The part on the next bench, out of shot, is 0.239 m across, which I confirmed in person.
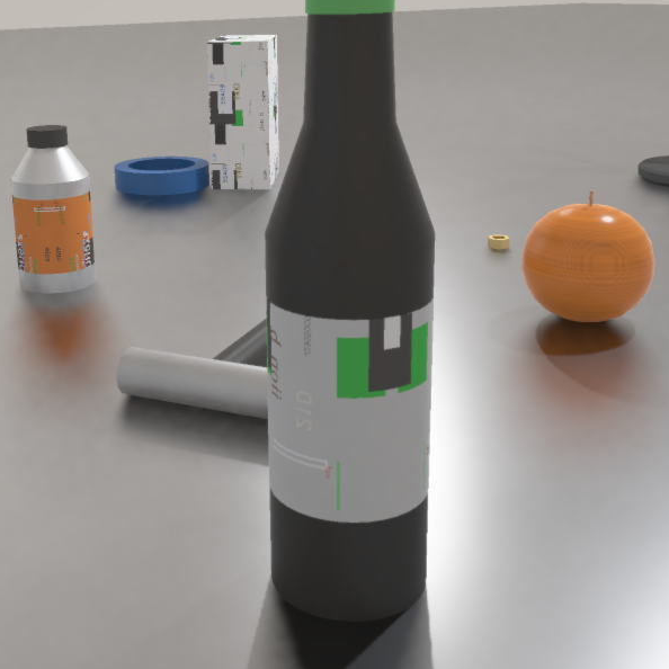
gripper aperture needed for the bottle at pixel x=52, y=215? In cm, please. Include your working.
Depth ≈ 75.5 cm
Opposite edges: (14, 211), (90, 206)
Apparent size = √((90 − 14)² + (211 − 206)²) = 76 px
Focal length ≈ 1010 px
Real size = depth × apparent size ÷ focal length = 75.5 × 76 ÷ 1010 = 5.7 cm
